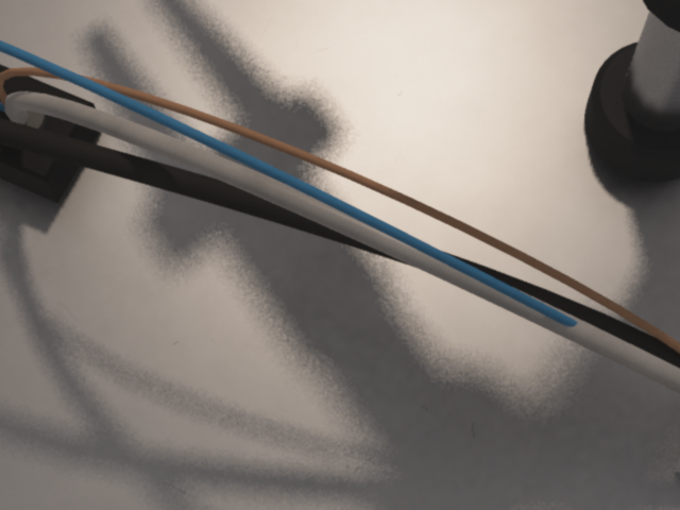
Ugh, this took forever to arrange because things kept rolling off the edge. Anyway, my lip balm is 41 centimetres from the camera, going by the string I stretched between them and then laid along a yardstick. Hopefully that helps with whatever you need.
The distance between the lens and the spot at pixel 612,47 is 78 centimetres.
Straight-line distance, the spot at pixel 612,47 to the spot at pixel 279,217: 28 centimetres.
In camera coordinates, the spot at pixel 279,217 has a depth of 59.6 centimetres.
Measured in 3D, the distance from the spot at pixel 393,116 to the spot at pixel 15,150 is 21 centimetres.
